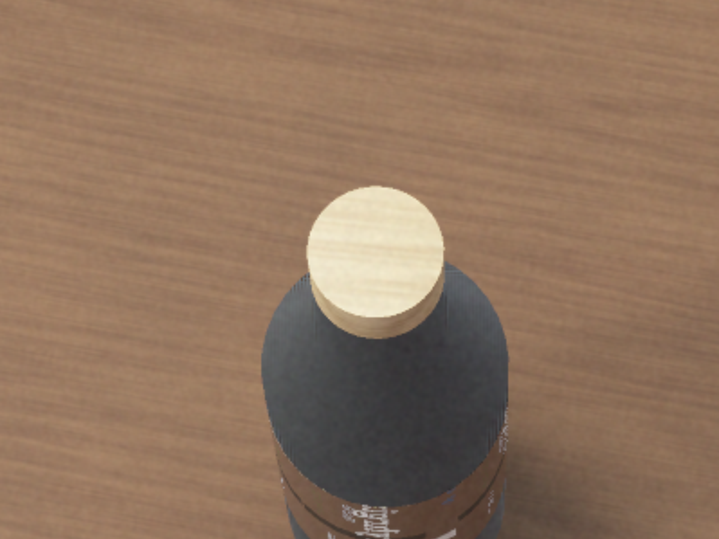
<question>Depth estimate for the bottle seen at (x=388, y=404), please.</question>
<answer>Looks like 92.1 cm.</answer>
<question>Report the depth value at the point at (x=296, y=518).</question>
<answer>Maybe 104.2 cm.</answer>
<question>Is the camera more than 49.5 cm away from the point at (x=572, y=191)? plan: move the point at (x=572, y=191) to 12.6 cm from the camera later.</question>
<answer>yes</answer>
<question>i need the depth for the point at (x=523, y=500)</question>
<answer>Looks like 108.8 cm.</answer>
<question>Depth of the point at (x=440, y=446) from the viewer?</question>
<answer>The camera is 94.1 cm from the point at (x=440, y=446).</answer>
